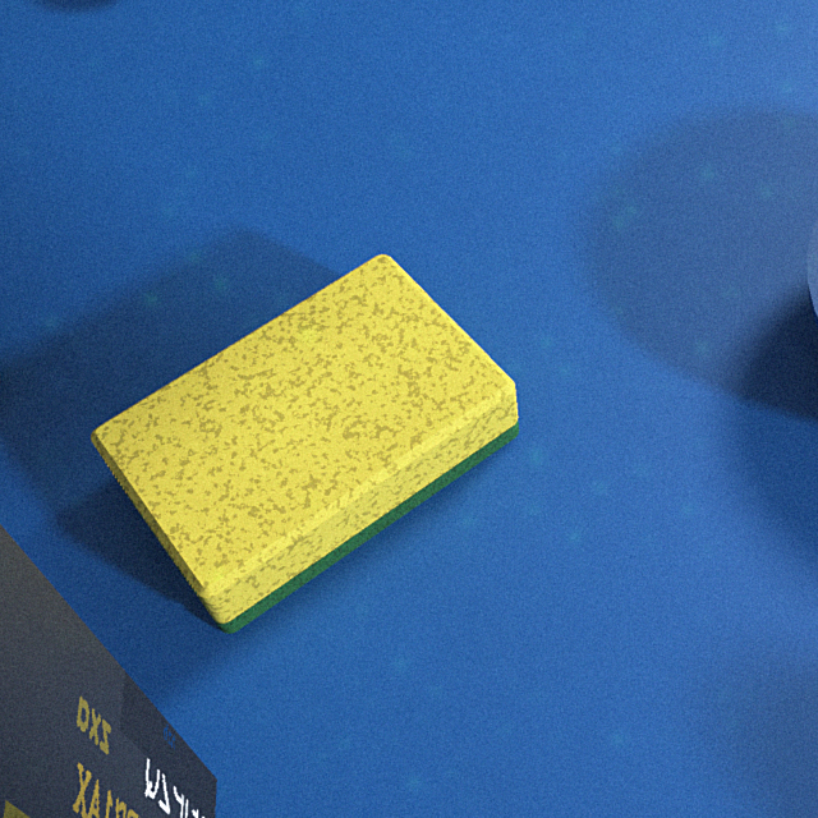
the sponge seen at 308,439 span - 10.2 centimeters
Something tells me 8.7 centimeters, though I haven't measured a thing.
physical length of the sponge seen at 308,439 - 10.2 centimeters
